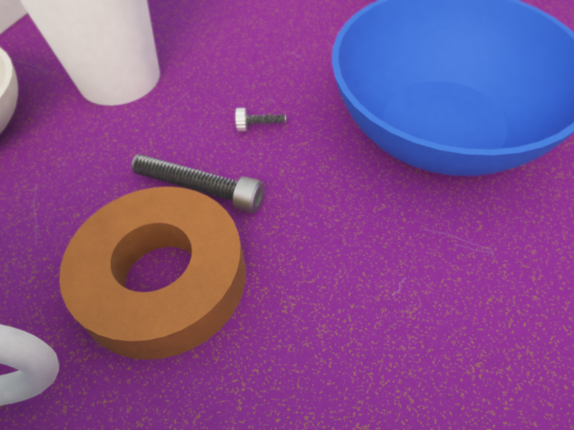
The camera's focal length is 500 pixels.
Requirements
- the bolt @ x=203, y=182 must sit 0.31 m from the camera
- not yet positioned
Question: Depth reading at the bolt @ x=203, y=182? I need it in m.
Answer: 0.23

